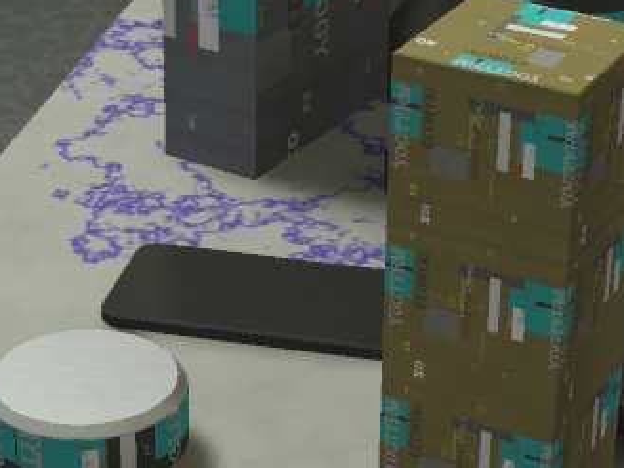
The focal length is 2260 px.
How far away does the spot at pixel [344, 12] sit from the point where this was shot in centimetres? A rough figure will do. 122
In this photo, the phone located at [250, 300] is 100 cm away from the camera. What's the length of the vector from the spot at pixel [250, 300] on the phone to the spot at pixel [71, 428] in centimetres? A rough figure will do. 16
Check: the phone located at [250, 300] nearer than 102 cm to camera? Yes
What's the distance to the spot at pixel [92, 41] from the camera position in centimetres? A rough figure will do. 317
